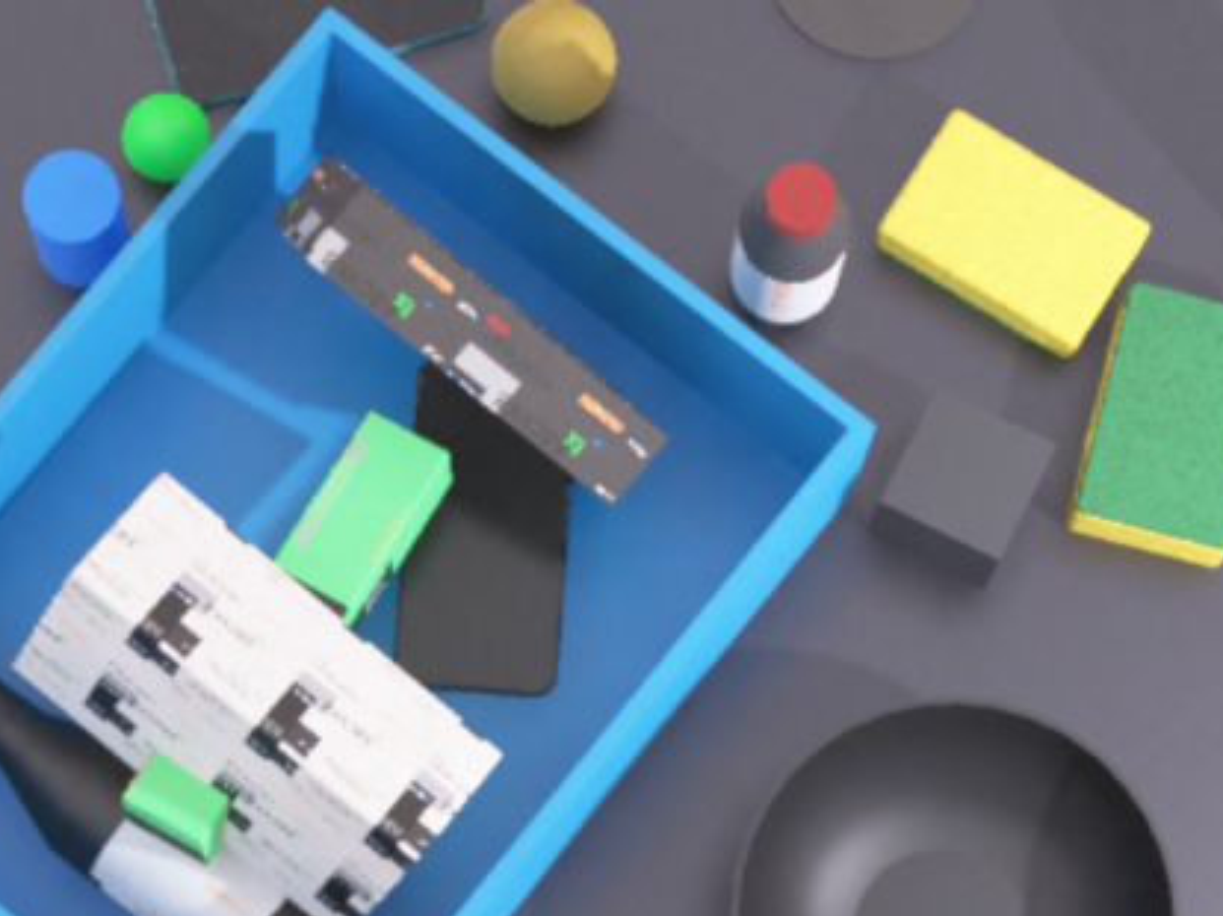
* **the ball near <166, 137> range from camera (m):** 2.02
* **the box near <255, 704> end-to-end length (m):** 0.19
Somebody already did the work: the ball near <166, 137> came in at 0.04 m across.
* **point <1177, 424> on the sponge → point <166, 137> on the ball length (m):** 0.49
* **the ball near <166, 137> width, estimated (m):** 0.04
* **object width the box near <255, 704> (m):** 0.09
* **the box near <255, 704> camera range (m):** 1.92
